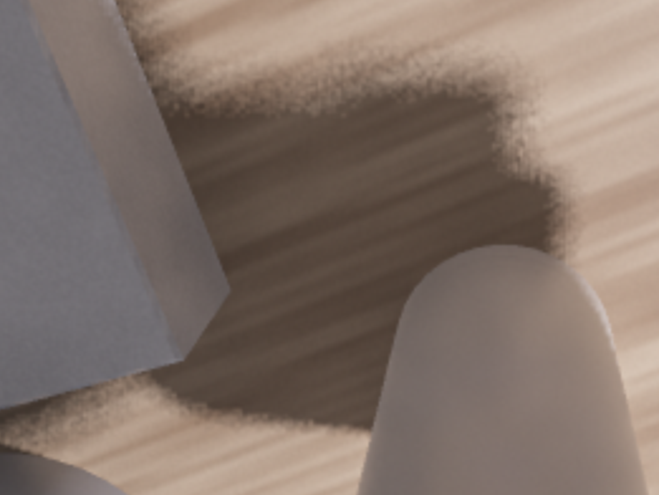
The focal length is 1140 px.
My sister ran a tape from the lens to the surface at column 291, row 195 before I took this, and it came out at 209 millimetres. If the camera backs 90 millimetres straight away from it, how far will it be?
That comes to 299 millimetres.
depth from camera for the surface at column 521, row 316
170 millimetres from the camera.
